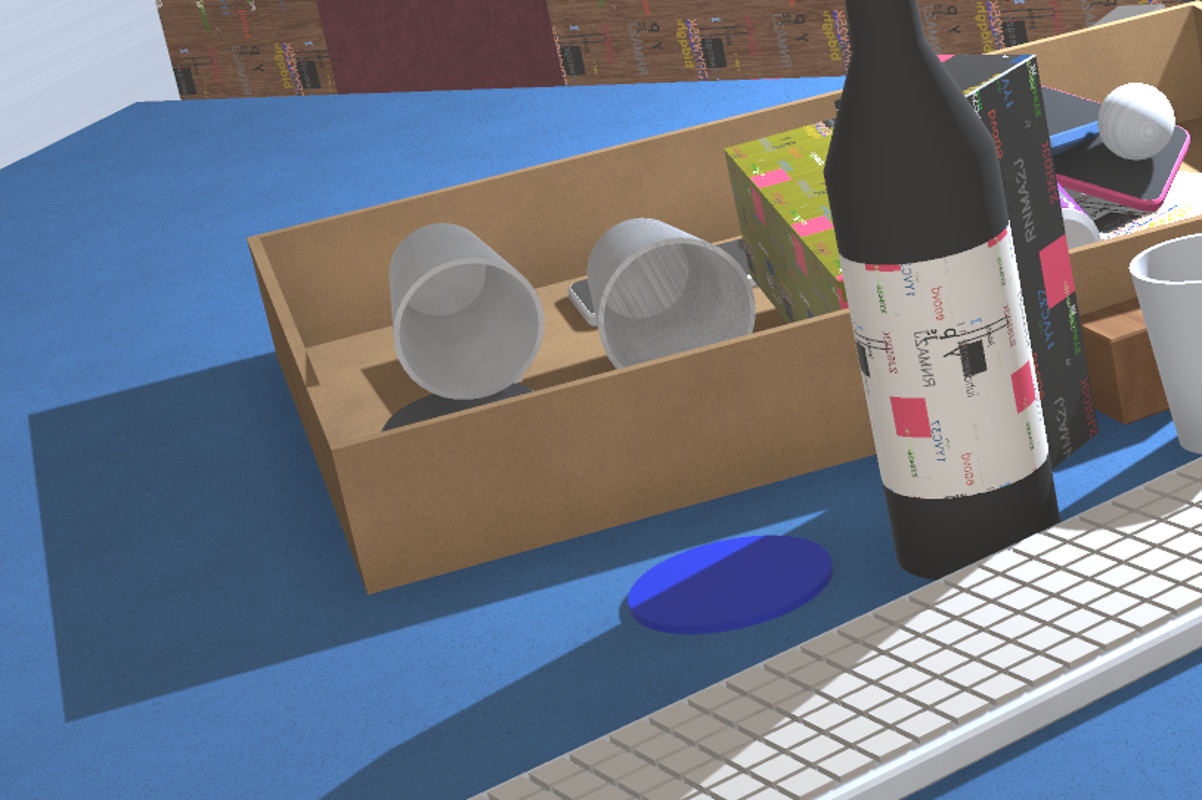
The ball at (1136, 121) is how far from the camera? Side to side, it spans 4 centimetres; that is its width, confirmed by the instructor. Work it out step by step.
Real size ≈ 4.0 cm (as stated)
Edge pixels: (1097, 121), (1173, 121)
Size in pixels = 1173 - 1097 = 76 px
Focal length ≈ 3220 px
Depth = focal length × real size / size in pixels = 3220 × 4.0 / 76 = 169.5 cm
